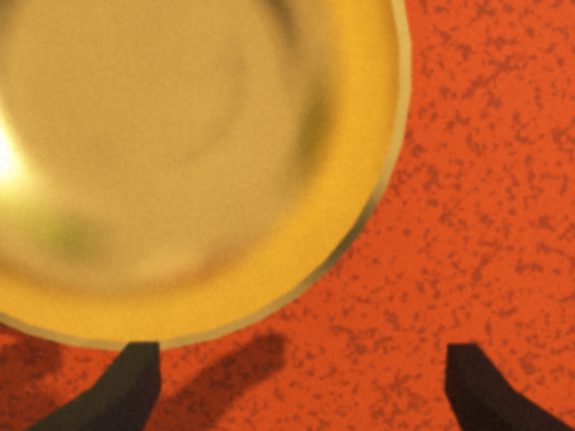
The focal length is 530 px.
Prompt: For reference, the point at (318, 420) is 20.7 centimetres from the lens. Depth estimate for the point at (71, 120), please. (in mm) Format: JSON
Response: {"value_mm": 172}

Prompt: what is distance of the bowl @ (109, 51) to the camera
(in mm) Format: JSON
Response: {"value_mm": 166}

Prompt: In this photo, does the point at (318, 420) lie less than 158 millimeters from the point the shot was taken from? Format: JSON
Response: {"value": false}

